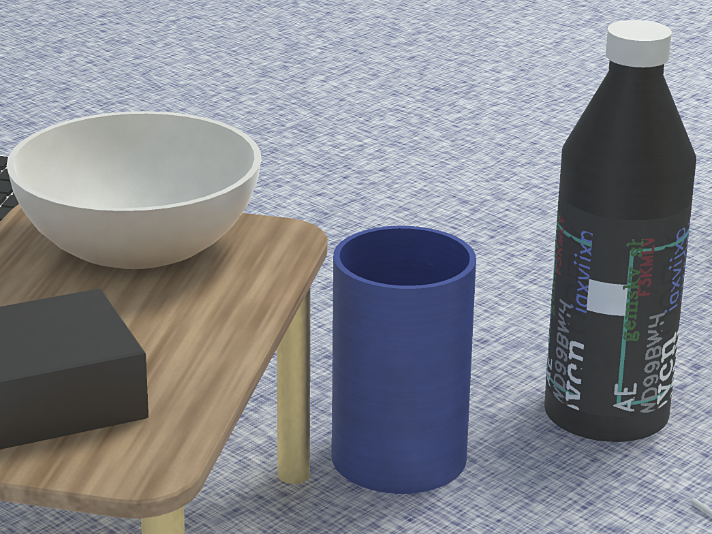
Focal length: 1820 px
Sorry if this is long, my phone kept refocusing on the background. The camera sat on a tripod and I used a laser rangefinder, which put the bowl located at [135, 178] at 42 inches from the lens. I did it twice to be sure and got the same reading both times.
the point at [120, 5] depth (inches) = 74.9
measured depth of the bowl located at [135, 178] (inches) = 42
